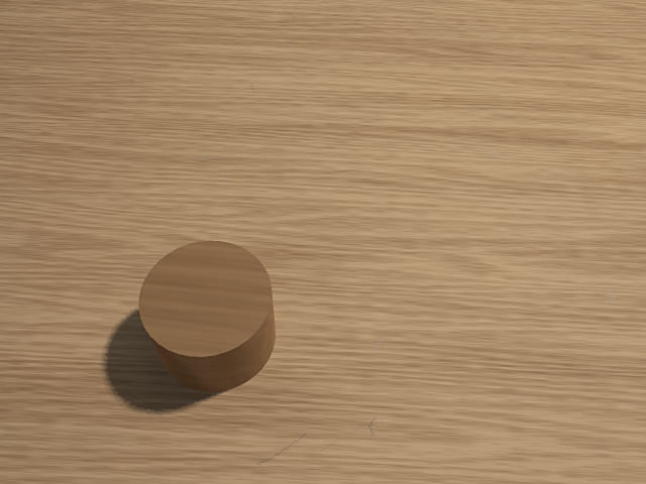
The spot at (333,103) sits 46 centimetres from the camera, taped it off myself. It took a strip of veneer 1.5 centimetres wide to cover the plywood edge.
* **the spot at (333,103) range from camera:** 46 centimetres
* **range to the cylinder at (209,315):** 31 centimetres
